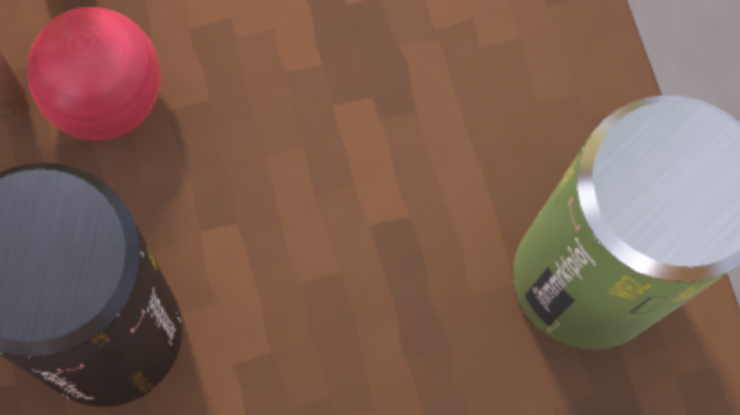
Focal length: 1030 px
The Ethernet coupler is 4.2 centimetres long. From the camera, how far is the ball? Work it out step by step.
Actual size ~ 5.4 cm
Edge pixels: (27, 73), (158, 73)
Size in the image = 158 - 27 = 131 px
Distance = focal length * actual size / size in the image = 1030 * 5.4 / 131 = 42.5 cm
